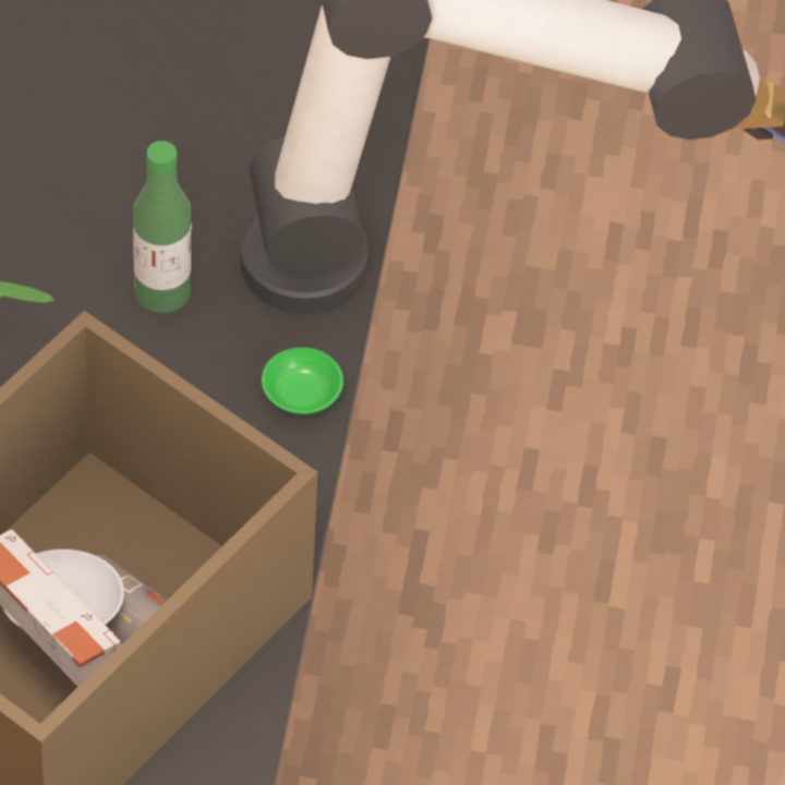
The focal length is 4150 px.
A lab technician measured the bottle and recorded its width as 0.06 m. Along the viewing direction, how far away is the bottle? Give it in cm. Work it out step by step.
Actual size = 6.0 cm (as stated)
Edge pixels: (133, 226), (190, 226)
Size in pixels = 190 − 133 = 57 px
Depth = focal length × actual size / size in pixels = 4150 × 6.0 / 57 = 436.8 cm
